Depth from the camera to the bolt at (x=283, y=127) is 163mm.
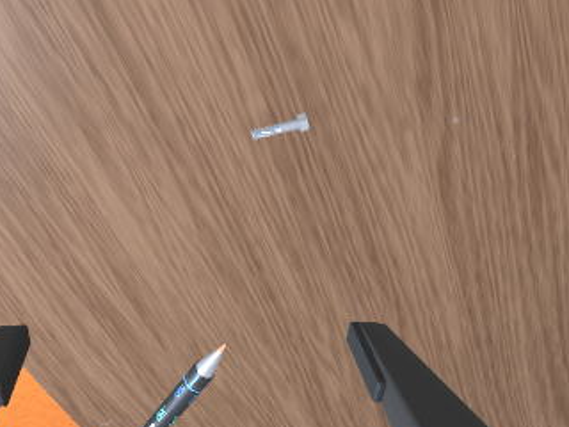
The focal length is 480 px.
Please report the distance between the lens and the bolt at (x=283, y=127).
163mm.

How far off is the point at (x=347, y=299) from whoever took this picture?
212mm.

